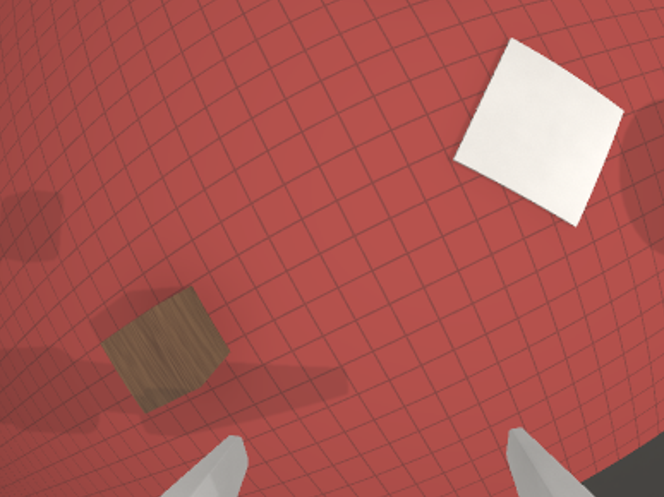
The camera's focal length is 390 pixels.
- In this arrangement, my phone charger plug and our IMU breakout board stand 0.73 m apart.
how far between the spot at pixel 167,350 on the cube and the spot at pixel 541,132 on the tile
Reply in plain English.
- That's roughly 0.194 m.
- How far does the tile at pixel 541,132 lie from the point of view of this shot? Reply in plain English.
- Its depth is about 0.157 m.
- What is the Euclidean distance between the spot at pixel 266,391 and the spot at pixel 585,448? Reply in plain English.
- Roughly 0.197 m.
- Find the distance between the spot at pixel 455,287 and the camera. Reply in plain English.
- Approximately 0.175 m.
